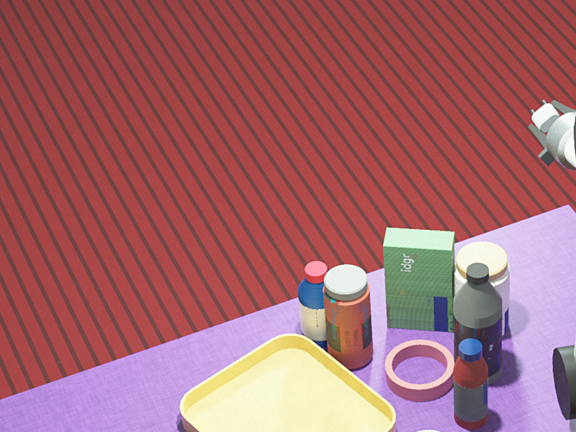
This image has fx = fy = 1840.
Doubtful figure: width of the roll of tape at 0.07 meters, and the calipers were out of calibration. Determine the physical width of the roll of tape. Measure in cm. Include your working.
Depth: about 248.7 cm
Endpoints: (385, 370), (452, 370)
Apparent span = 452 - 385 = 67 px
True span = depth * apparent span / focal length = 248.7 * 67 / 1840 = 9.1 cm
